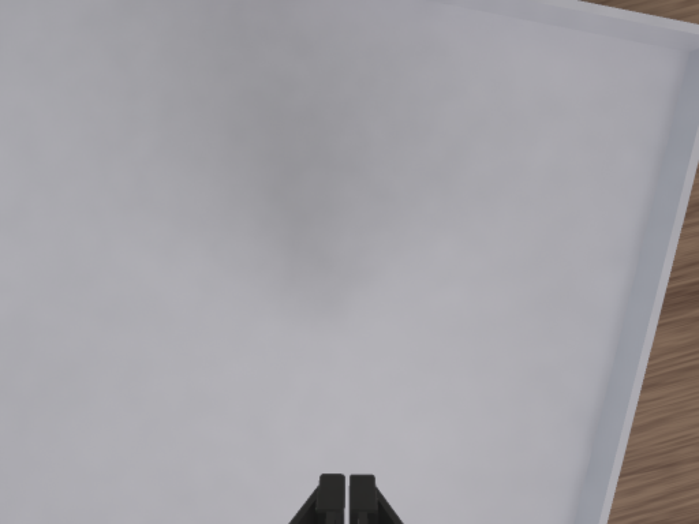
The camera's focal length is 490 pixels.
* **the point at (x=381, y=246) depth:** 20 centimetres
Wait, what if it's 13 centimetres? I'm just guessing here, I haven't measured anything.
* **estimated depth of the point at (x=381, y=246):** 20 centimetres
